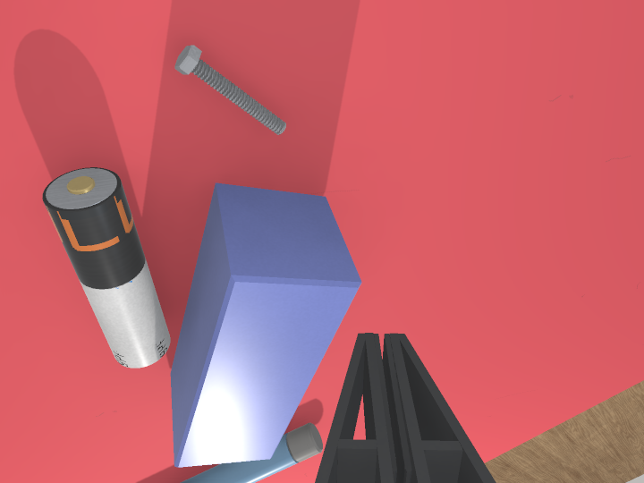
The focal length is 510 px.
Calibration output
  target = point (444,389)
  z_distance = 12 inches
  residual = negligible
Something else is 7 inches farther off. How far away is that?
19 inches.
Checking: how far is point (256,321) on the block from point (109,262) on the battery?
1.9 inches.
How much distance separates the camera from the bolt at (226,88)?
5.5 inches.
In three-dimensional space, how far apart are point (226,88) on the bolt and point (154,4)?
1 inch.
